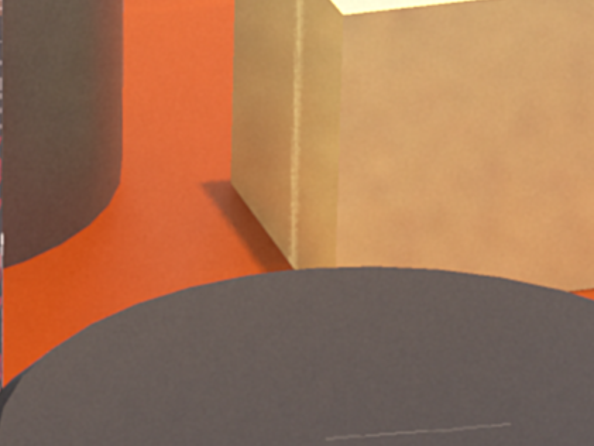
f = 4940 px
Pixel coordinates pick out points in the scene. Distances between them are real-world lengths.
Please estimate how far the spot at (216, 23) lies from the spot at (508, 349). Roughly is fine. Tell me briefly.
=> Around 34cm.
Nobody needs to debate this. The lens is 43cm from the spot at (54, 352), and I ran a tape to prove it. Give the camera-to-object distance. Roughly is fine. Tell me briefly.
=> 43cm.
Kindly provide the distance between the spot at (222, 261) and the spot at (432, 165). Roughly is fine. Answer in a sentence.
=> I get 4cm.
